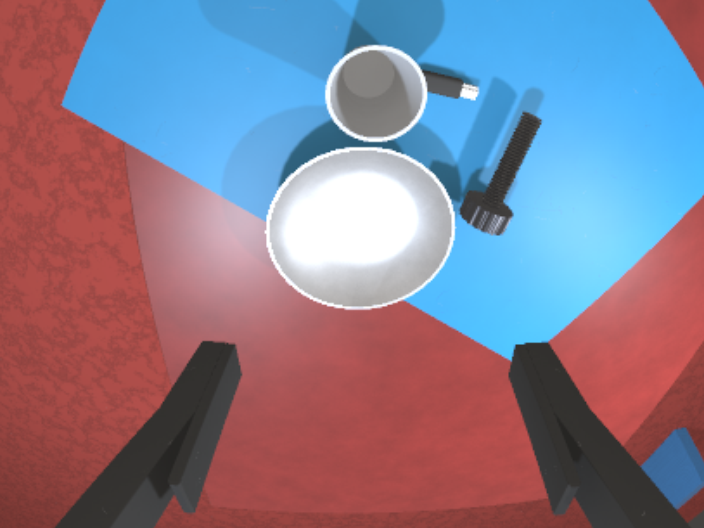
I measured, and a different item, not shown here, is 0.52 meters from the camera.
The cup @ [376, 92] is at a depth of 0.36 meters.
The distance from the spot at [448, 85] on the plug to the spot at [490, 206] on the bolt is 0.116 meters.
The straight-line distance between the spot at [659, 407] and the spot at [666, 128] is 2.329 meters.
